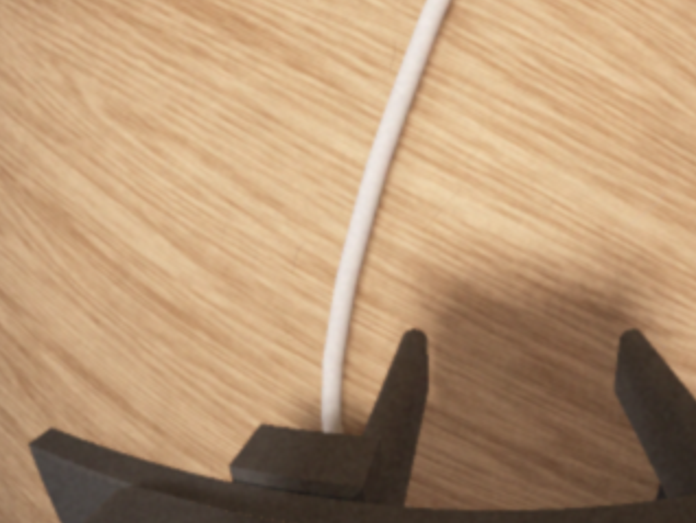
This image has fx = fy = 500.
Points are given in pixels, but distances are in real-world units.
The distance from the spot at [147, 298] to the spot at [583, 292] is 0.14 metres.
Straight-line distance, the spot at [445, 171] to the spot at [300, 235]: 0.045 metres.
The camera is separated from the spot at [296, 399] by 0.158 metres.
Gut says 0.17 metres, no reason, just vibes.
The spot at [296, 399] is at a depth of 0.158 metres.
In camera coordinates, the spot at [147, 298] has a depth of 0.166 metres.
